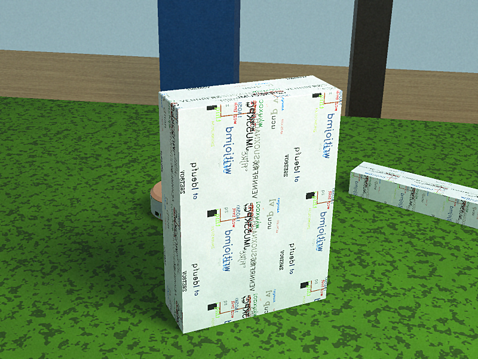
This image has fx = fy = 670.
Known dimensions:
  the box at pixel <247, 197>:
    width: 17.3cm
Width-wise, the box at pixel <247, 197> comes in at 17.3cm.
